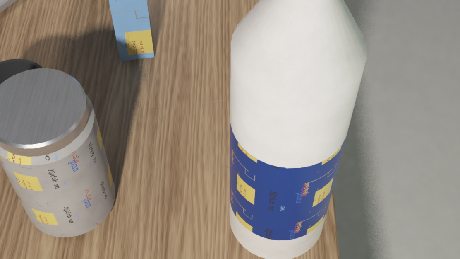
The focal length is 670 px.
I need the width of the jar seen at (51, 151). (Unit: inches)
Approx. 3.2 inches.
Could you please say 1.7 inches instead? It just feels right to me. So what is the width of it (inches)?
Approx. 3.2 inches.
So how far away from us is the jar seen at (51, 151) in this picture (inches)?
Approx. 19.8 inches.
